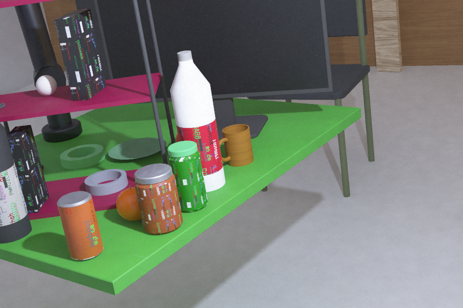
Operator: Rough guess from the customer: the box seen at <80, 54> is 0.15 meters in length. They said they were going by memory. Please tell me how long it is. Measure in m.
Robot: 0.19
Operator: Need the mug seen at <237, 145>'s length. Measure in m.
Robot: 0.11
